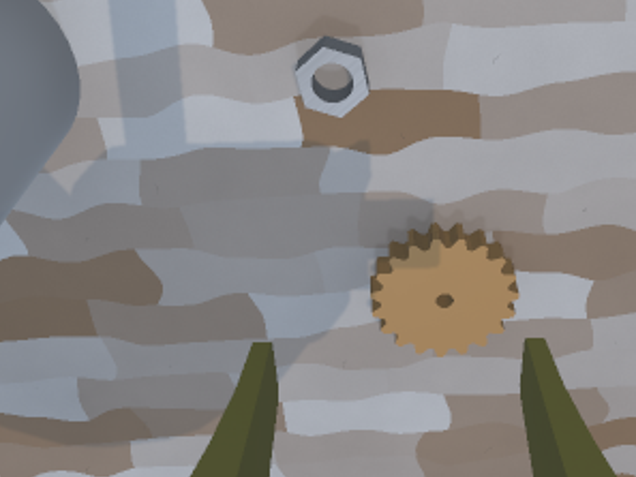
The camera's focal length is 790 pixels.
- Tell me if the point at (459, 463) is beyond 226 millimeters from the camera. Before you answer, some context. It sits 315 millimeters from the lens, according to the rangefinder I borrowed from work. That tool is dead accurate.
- Yep.
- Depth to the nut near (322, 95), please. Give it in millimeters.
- 226 millimeters.
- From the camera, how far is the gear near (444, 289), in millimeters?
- 256 millimeters.
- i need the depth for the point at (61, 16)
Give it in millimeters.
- 225 millimeters.
